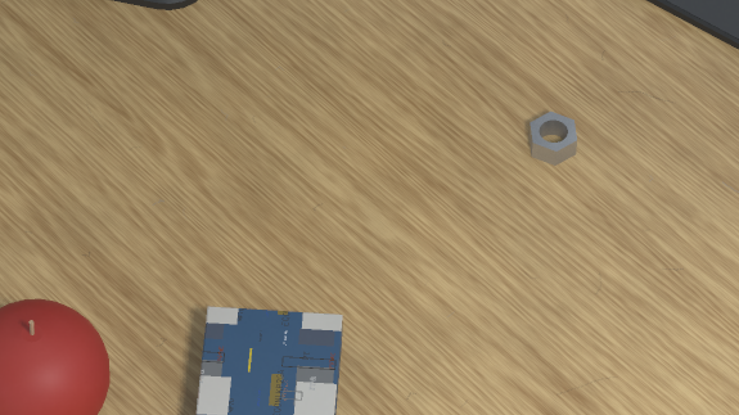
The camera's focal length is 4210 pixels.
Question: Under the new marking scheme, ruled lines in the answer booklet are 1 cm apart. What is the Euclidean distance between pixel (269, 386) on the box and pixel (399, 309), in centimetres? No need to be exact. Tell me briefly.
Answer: approx 10 cm

